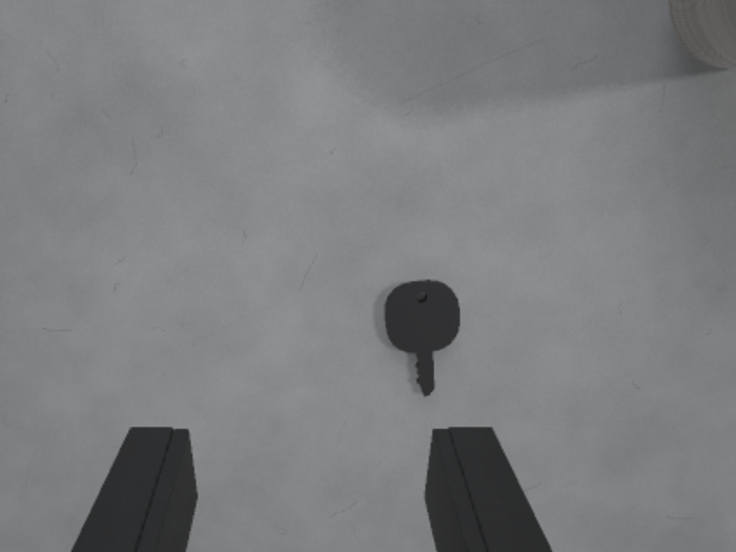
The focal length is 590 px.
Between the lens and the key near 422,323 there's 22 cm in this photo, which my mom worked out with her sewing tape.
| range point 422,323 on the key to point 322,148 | 7.3 cm |
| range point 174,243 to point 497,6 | 13.4 cm |
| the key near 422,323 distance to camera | 22 cm |
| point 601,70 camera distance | 20.6 cm |
